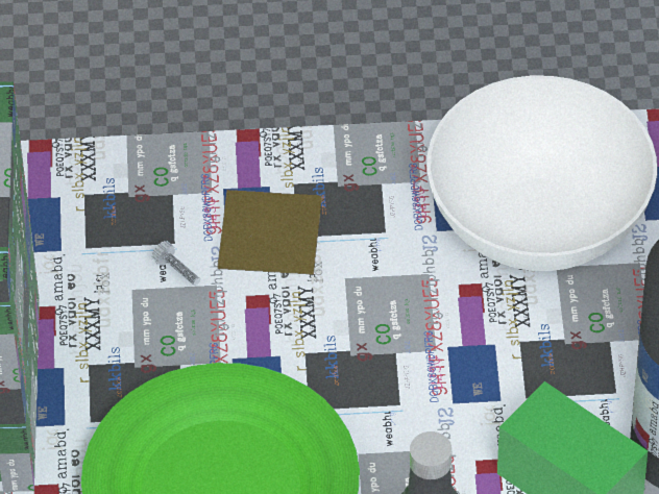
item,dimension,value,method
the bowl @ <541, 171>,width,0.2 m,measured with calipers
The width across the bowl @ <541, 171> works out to 0.2 m.
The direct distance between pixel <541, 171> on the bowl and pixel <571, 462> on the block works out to 0.4 m.
